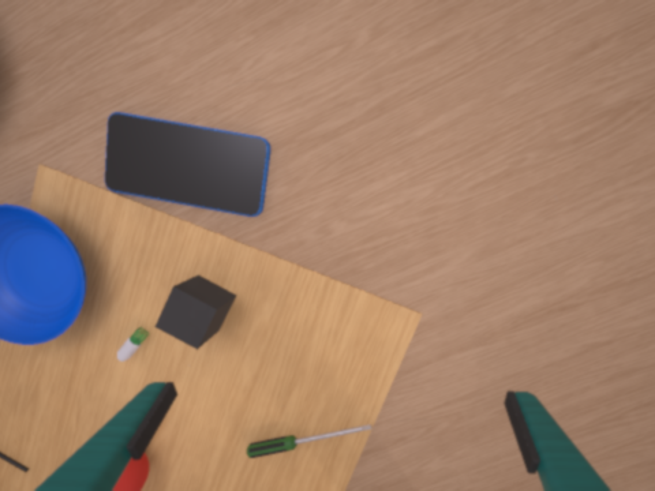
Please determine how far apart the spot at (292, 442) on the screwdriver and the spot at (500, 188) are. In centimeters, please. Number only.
33
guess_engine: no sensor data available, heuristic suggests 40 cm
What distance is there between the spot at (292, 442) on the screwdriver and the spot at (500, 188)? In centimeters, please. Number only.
33
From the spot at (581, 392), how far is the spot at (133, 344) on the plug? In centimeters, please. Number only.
47
